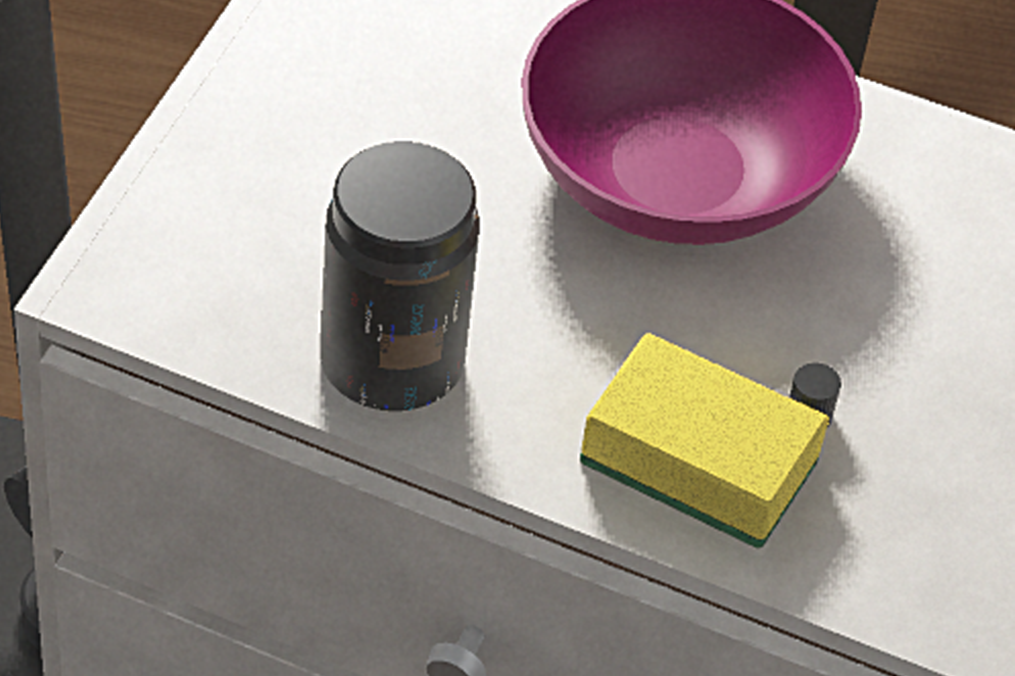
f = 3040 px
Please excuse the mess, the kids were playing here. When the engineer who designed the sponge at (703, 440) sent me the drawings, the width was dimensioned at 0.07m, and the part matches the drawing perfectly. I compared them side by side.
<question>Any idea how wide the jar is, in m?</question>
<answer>0.07</answer>
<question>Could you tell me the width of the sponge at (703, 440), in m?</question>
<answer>0.07</answer>
